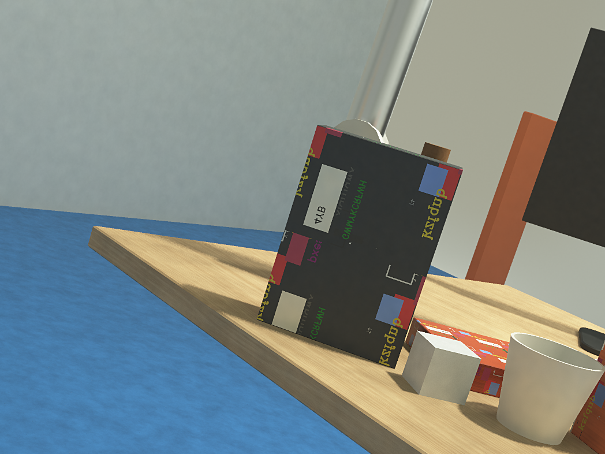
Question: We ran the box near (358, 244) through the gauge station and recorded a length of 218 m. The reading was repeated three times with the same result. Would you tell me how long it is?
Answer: I think there's been a mix-up: it looks like 218 mm, not 218 m.

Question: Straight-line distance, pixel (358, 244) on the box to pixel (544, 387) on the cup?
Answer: 230 mm.

